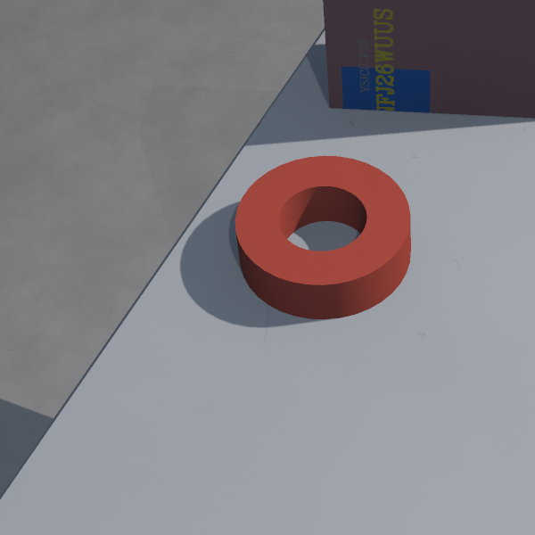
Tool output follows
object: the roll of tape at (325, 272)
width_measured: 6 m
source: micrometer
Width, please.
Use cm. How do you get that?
6 m can't be right, so I'll go by the picture.
Depth ≈ 56.8 cm
Endpoints: (236, 237), (410, 237)
Size in the image = 410 − 236 = 174 px
Focal length ≈ 1590 px
Real size = depth × size in the image ÷ focal length = 56.8 × 174 ÷ 1590 = 6.2 cm
